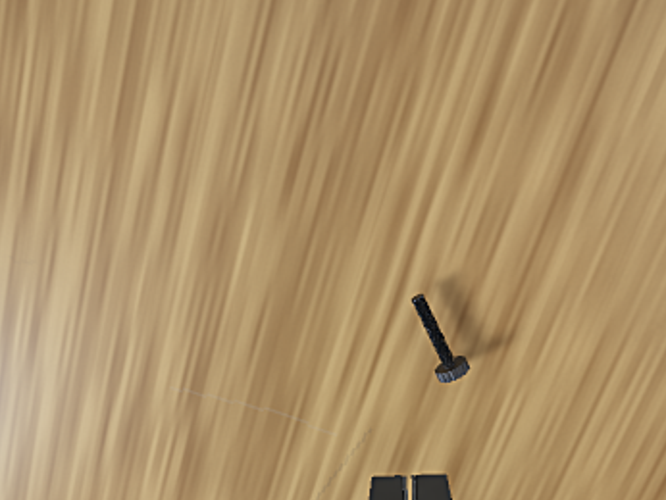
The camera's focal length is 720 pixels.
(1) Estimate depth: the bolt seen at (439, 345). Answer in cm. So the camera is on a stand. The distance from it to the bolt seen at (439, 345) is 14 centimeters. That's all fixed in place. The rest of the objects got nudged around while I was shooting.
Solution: The bolt seen at (439, 345) has a depth from the camera of 14 centimeters.
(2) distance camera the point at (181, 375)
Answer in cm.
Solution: The camera is separated from the point at (181, 375) by 15.8 centimeters.
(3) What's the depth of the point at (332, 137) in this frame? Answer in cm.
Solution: The point at (332, 137) sits 13.9 centimeters from the camera.
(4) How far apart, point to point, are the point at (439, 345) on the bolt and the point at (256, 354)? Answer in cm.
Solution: A straight line from the point at (439, 345) on the bolt to the point at (256, 354) would be 4 centimeters long.
